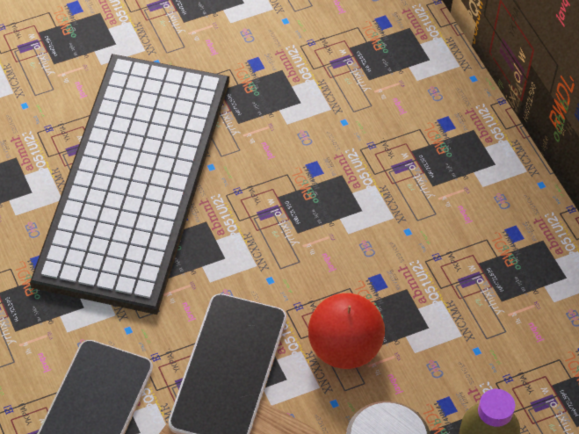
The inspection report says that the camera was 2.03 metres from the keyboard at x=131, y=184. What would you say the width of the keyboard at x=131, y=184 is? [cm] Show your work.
Depth = 203.0 cm (your figure)
Opposite edges: (72, 164), (192, 201)
Apparent size = √((192 - 72)² + (201 - 164)²) = 126 px
Focal length ≈ 1800 px
Physical size = depth × apparent size / focal length = 203.0 × 126 / 1800 = 14.2 cm
